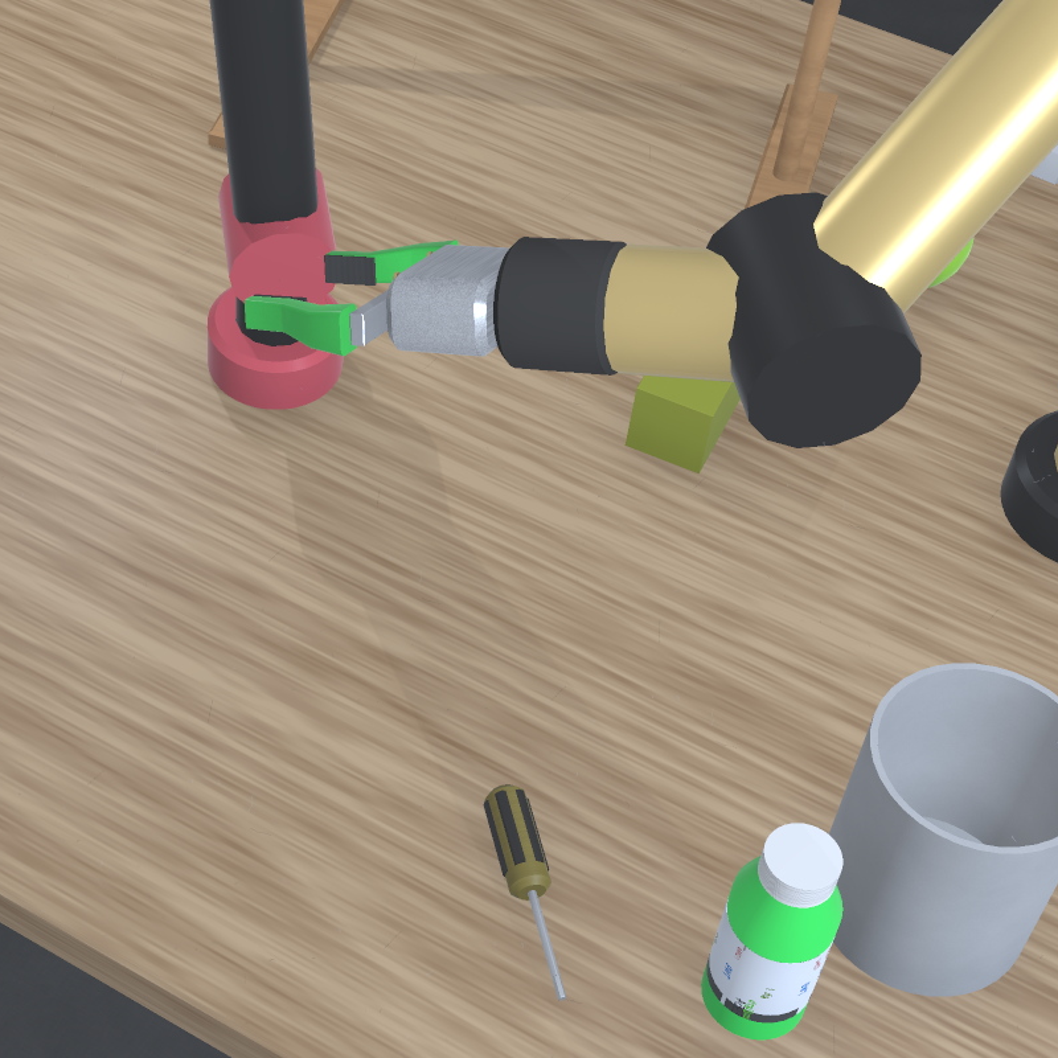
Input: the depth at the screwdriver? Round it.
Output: 0.98 meters
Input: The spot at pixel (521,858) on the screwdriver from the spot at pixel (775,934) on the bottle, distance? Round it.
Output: 0.13 meters
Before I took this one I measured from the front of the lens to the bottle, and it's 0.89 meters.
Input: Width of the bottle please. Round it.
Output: 0.04 meters
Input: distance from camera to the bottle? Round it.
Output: 0.89 meters
